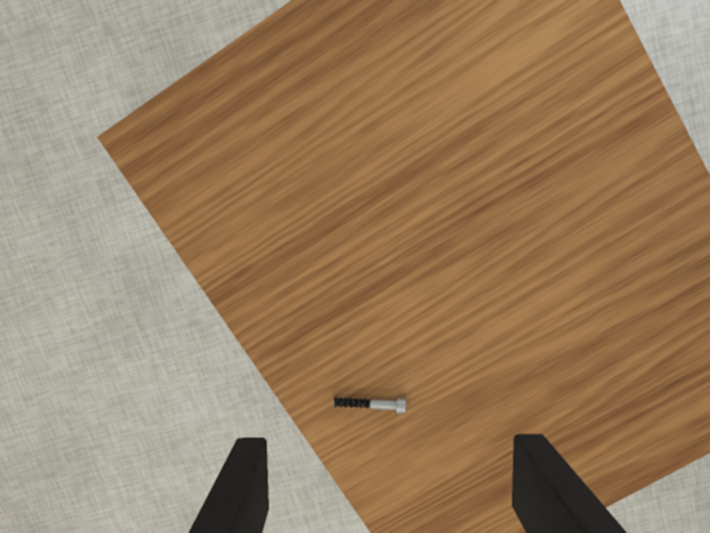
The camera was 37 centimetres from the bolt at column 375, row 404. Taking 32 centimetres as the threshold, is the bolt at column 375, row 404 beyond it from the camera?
yes
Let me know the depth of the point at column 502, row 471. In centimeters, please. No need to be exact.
about 39 centimetres
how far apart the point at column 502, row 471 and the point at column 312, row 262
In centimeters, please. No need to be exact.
about 23 centimetres
